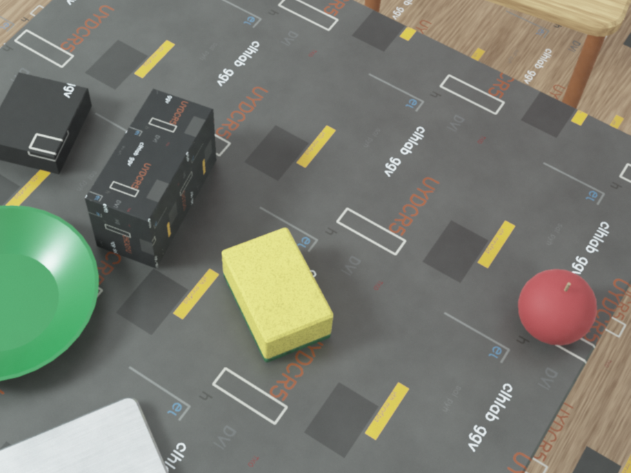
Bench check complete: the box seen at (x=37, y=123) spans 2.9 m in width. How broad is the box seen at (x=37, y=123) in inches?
It looks closer to 2.9 inches, so I'd double-check that 2.9 m.

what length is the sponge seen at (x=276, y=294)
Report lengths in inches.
It's about 3.8 inches long.

